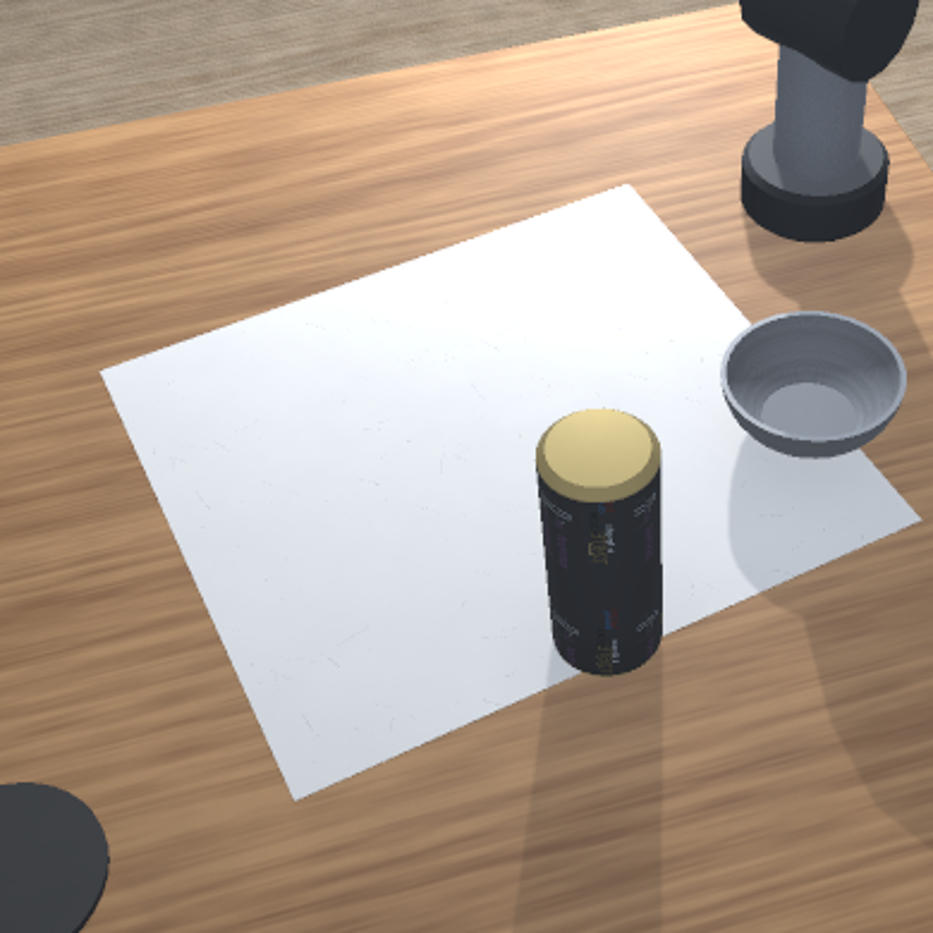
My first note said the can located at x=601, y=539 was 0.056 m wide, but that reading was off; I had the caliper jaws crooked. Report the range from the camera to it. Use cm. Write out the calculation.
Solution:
Real size ≈ 5.1 cm
Edge pixels: (544, 543), (661, 543)
Size in pixels = 661 − 544 = 117 px
Focal length ≈ 1570 px
Distance from the camera = focal length × real size ÷ size in pixels = 1570 × 5.1 ÷ 117 = 68.4 cm
